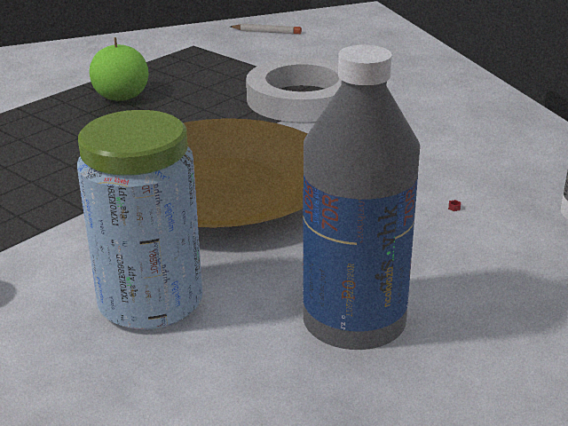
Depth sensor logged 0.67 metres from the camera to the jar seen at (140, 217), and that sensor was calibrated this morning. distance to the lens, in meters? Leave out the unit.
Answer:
0.67
